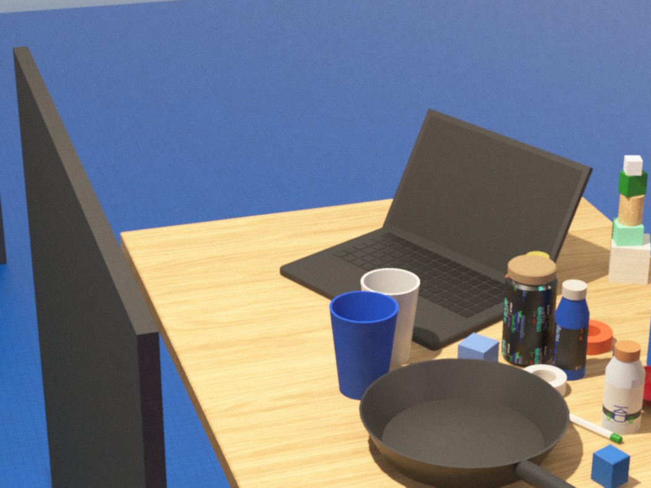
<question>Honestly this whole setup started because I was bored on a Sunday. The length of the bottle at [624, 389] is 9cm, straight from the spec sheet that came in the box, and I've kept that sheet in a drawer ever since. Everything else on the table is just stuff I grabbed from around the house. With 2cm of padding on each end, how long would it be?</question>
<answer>13cm</answer>
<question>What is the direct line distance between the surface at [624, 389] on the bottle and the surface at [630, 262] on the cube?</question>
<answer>32cm</answer>
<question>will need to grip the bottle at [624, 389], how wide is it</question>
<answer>4cm</answer>
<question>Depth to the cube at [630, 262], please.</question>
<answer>170cm</answer>
